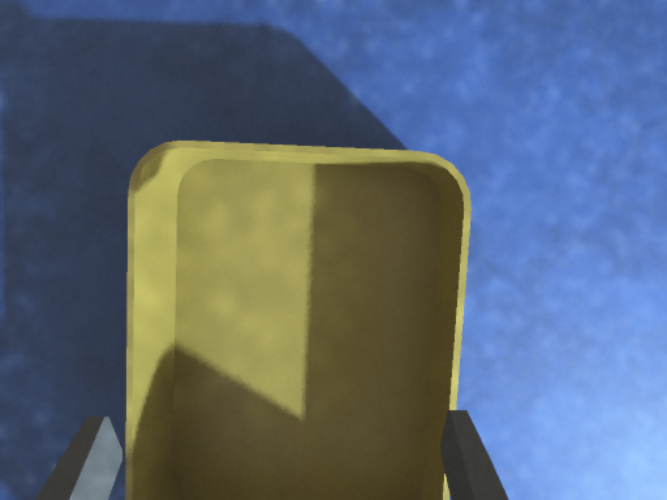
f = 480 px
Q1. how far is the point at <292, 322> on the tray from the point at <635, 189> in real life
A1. 0.159 m

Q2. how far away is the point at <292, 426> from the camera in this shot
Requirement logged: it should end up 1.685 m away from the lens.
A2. 0.22 m

